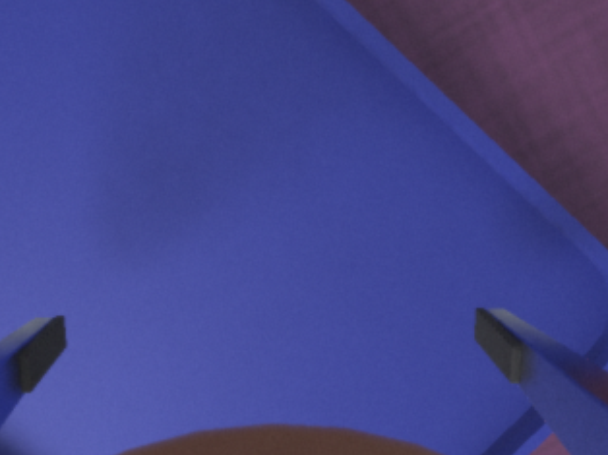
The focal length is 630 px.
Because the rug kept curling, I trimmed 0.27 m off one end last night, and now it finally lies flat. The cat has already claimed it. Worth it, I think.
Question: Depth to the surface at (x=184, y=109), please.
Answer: Roughly 0.16 m from the viewpoint.

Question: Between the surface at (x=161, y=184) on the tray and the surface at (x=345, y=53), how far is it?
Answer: That's roughly 0.058 m.

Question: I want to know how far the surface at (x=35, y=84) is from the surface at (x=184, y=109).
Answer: About 0.038 m.

